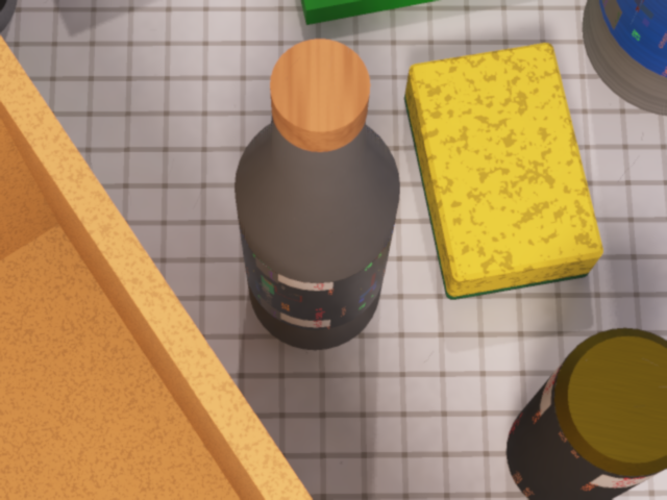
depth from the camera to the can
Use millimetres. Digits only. 496
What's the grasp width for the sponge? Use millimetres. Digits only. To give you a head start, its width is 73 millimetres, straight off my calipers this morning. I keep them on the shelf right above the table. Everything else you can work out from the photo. 73
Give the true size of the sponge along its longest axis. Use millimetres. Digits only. 110
